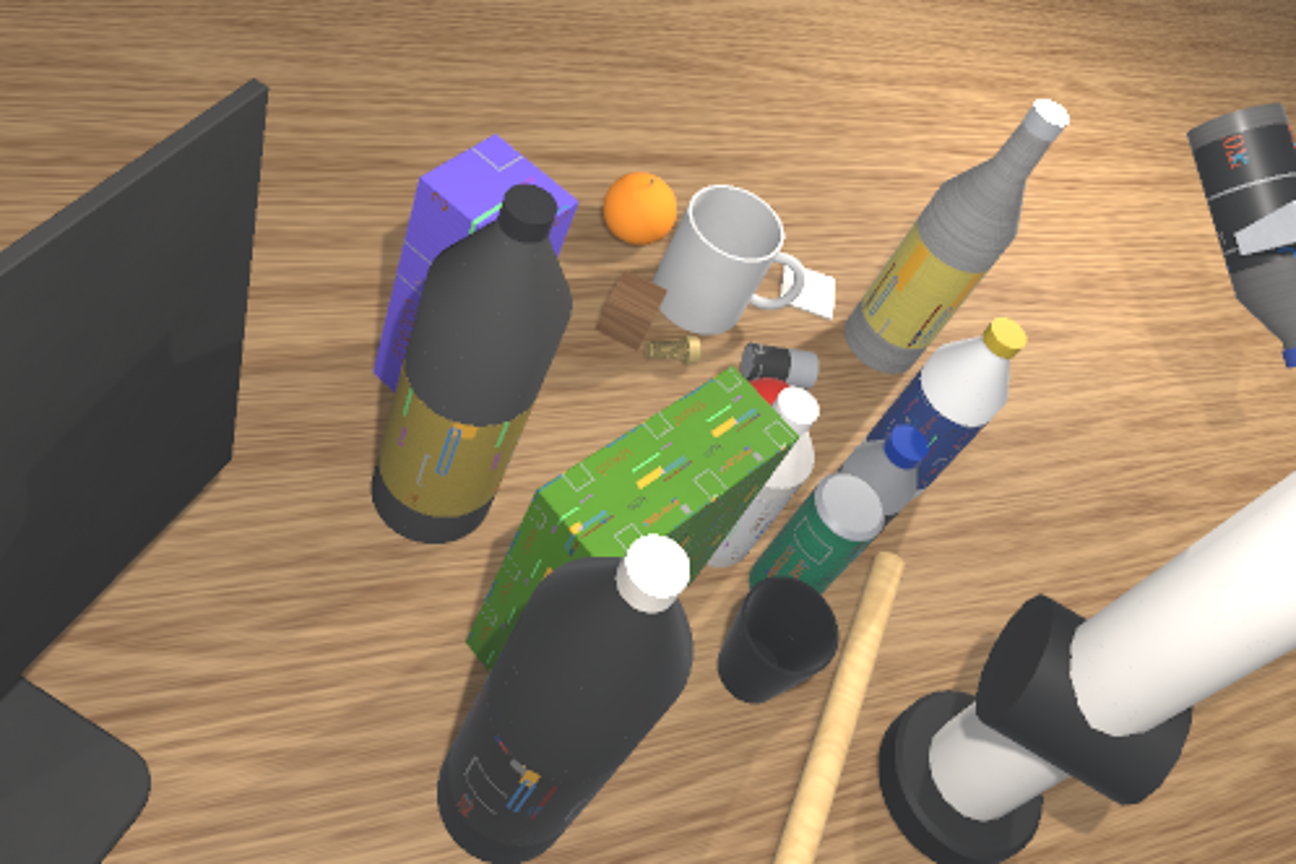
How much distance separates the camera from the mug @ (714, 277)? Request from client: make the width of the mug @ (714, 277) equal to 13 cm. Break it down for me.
True size ≈ 11.5 cm
Endpoints: (663, 285), (781, 230)
Size in the image = √((781 − 663)² + (285 − 230)²) = 130 px
Focal length ≈ 1160 px
Distance = focal length × true size / size in the image = 1160 × 11.5 / 130 = 102.6 cm
